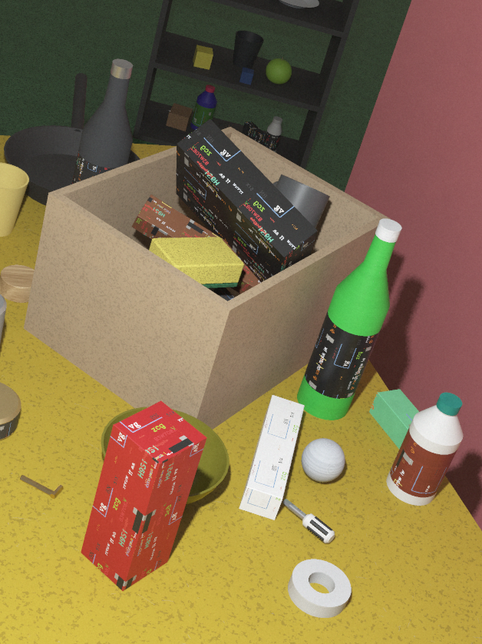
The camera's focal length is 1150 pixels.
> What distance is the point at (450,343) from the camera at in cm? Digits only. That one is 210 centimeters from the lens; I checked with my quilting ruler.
210
